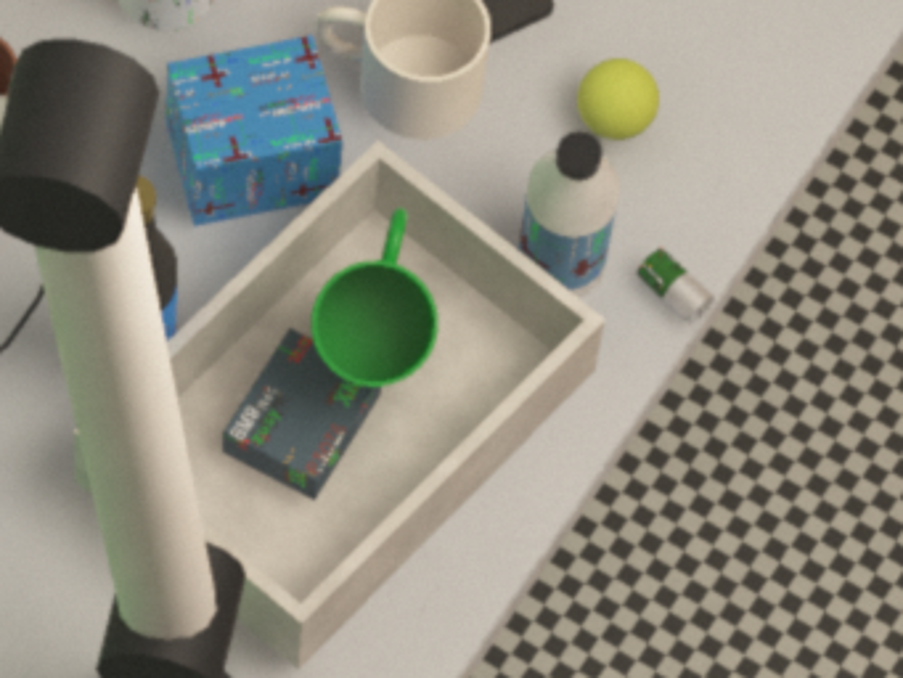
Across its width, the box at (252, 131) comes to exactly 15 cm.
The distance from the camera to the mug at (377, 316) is 436 cm.
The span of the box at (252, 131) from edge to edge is 15 cm.
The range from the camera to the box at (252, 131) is 442 cm.
